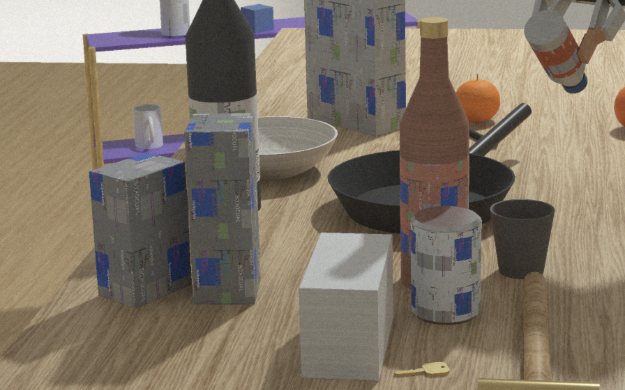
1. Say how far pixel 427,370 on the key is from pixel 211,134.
~0.34 metres
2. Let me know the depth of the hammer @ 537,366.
~1.4 metres
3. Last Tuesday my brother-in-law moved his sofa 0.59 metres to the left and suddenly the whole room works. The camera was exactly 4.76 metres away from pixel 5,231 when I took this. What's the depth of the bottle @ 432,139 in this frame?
~1.66 metres
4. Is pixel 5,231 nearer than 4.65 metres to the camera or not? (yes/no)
No
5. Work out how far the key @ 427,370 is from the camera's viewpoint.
~1.52 metres
